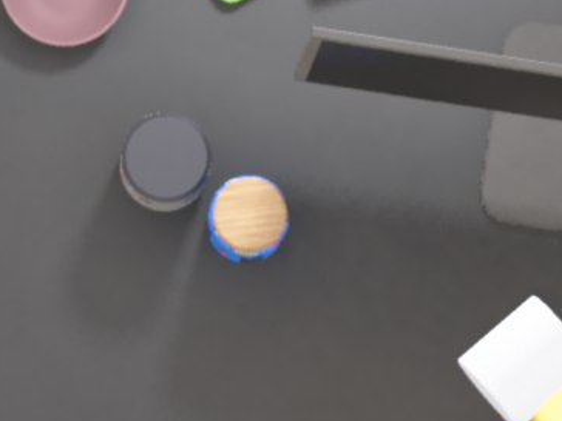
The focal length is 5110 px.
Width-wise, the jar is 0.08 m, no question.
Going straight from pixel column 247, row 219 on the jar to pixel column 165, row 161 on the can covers 0.1 m.
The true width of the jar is 0.08 m.
